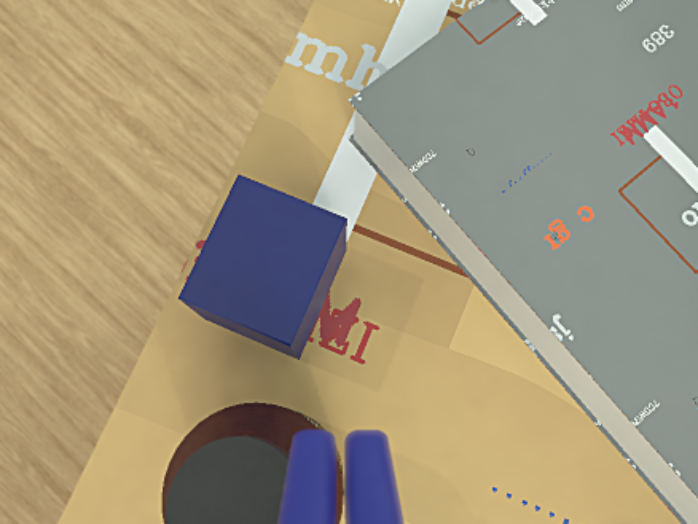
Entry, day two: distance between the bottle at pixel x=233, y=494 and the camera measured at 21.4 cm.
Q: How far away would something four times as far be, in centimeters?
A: 85.6
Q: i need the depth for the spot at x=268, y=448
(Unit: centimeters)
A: 21.7
